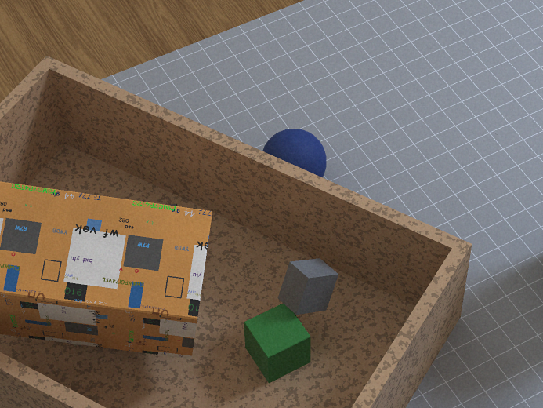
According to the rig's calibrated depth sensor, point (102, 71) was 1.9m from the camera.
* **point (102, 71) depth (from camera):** 1.9m
